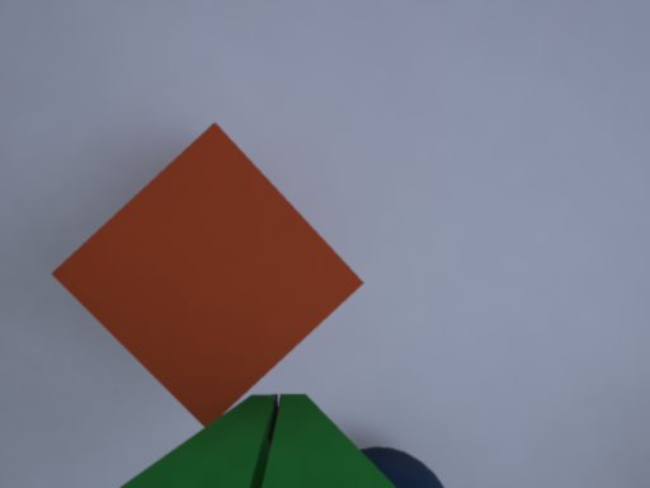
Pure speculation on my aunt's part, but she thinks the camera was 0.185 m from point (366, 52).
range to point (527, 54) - 0.214 m.
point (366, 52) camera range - 0.209 m.
